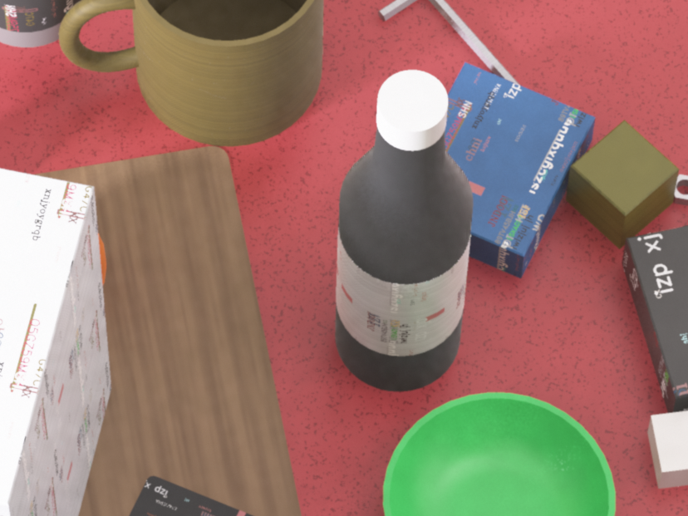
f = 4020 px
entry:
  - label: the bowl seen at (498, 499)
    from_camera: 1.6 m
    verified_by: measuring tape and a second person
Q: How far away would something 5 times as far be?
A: 8 m
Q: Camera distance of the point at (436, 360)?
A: 1.61 m
